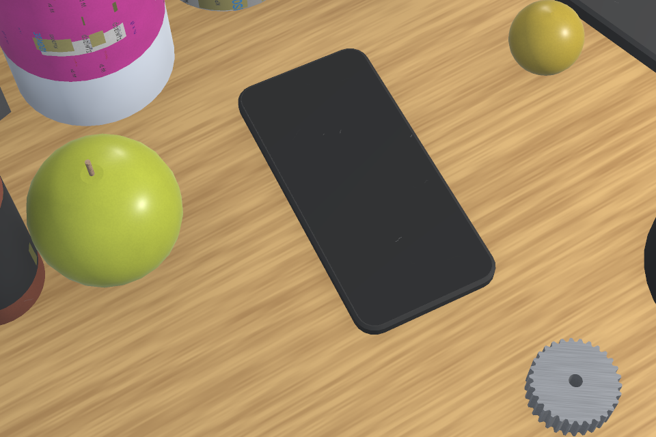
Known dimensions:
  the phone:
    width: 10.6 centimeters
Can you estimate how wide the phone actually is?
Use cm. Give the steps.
Physical size = 10.6 cm, as given
There's nothing to calculate: the width is 10.6 cm.
